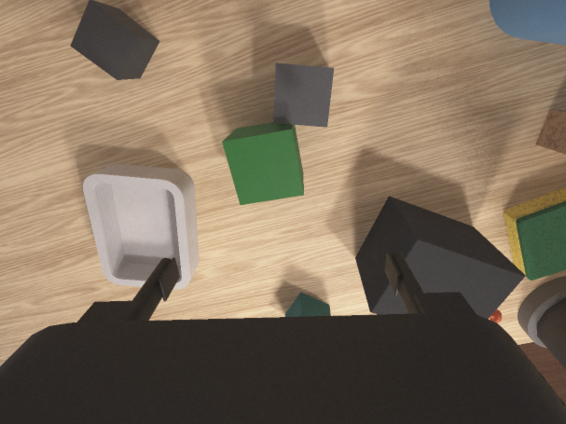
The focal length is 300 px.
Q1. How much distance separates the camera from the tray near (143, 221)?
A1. approximately 29.5 centimetres

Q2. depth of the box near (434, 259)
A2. approximately 20.9 centimetres

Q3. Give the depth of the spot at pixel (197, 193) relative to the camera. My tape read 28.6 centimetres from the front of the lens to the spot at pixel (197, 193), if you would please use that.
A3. 28.6 centimetres

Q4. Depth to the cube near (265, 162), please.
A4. approximately 21.7 centimetres

